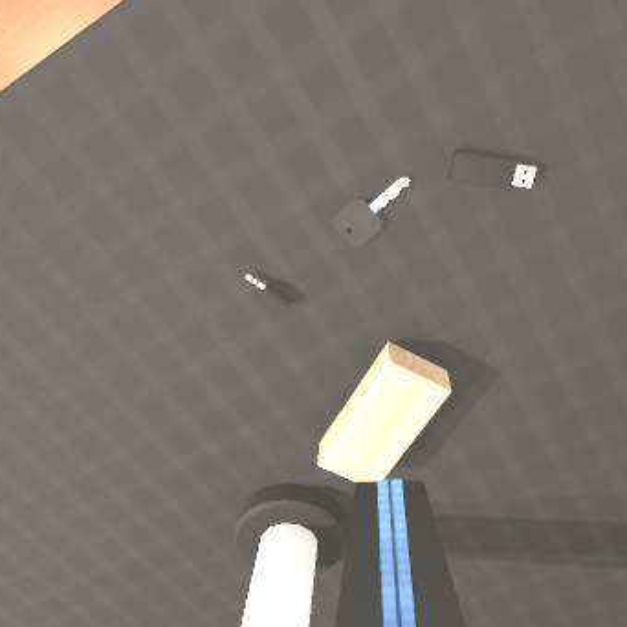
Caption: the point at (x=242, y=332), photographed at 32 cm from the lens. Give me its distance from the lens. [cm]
32 centimeters

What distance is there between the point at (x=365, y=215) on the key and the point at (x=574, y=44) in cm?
About 12.9 centimeters

